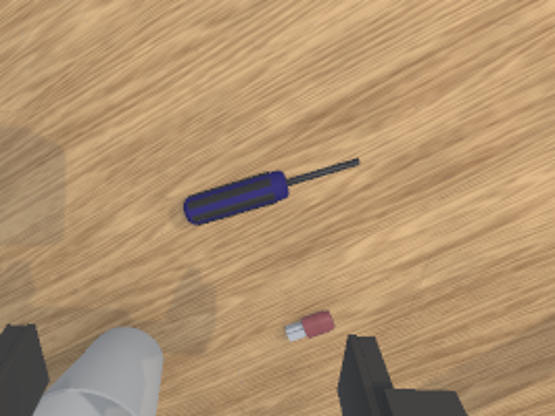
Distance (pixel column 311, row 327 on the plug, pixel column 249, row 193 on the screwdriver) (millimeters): 122
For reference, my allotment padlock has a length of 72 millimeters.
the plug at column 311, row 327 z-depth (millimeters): 363
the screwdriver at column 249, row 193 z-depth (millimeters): 325
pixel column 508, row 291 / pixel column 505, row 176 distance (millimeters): 93
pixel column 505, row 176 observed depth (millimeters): 346
